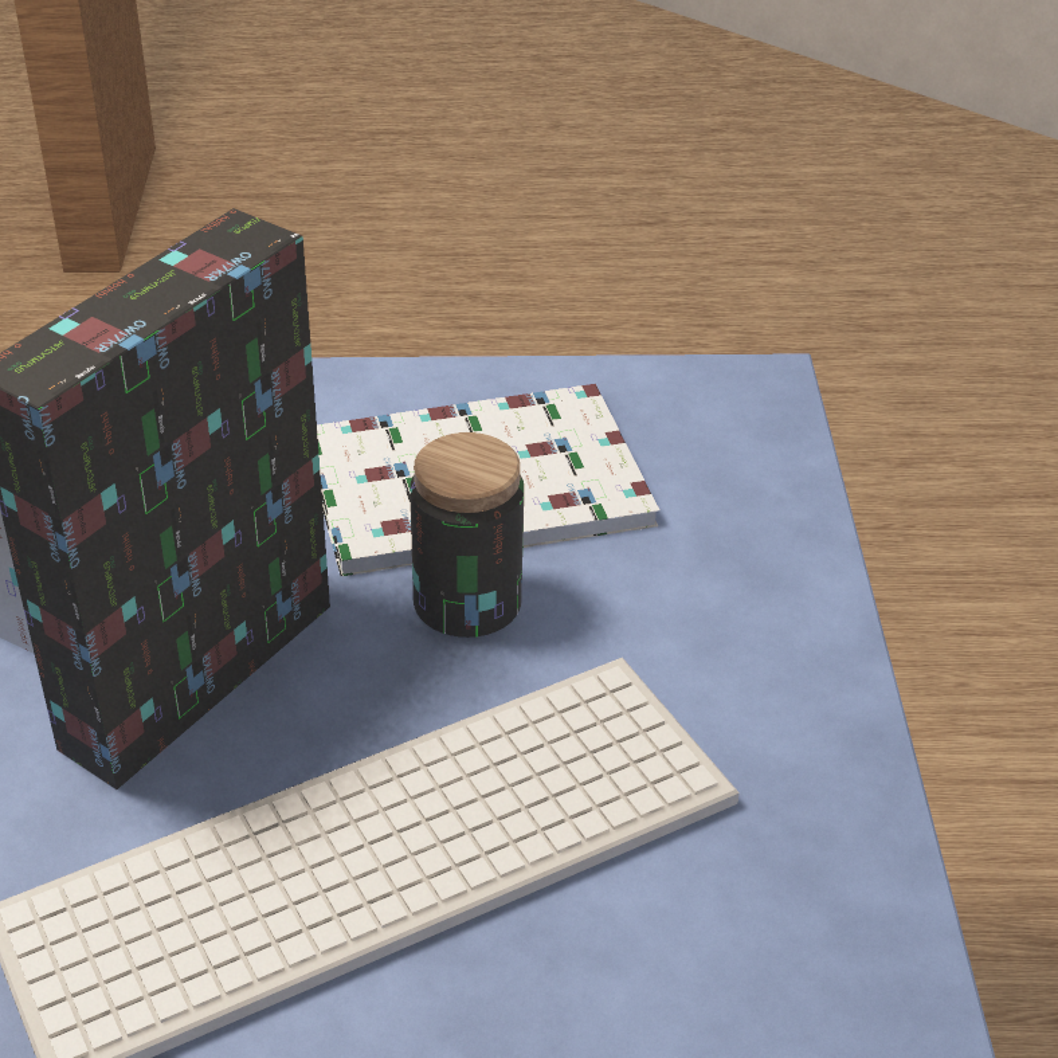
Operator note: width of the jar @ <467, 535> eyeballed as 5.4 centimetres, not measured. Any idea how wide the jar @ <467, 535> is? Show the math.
Distance ≈ 110.3 cm
Edges: (411, 535), (522, 535)
Size in pixels = 522 − 411 = 111 px
Focal length ≈ 1710 px
True size = distance × size in pixels / focal length = 110.3 × 111 / 1710 = 7.2 cm
